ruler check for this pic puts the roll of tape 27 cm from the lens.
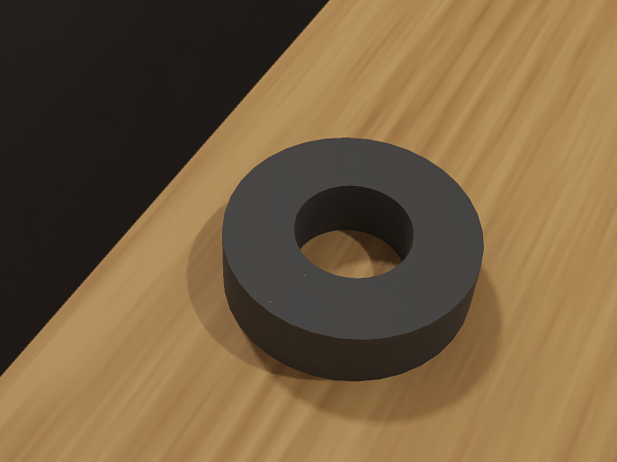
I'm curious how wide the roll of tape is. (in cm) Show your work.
Depth ≈ 27.0 cm (as stated)
Edge pixels: (223, 259), (481, 259)
Size in the image = 481 - 223 = 258 px
Focal length ≈ 1040 px
Physical size = depth × size in the image / focal length = 27.0 × 258 / 1040 = 6.7 cm
